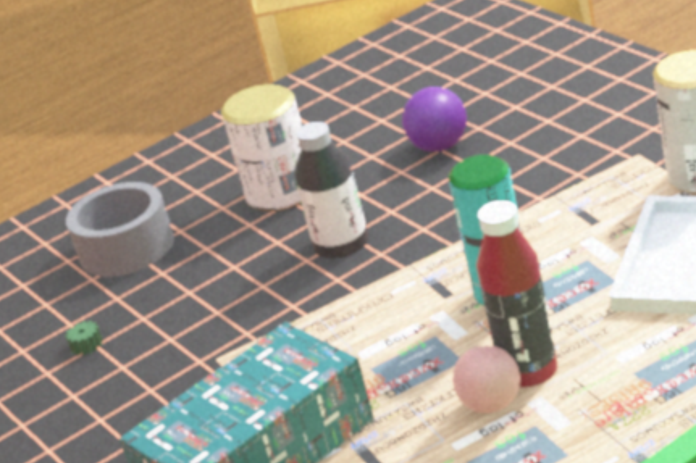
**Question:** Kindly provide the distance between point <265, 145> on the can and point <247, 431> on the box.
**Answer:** It comes to 0.43 m.

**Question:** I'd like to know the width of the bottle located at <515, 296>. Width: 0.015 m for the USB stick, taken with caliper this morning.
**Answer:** My estimate is 0.05 m.

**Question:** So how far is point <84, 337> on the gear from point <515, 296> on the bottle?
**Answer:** ~0.44 m

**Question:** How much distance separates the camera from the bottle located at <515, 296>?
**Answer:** It's about 1.39 m away.

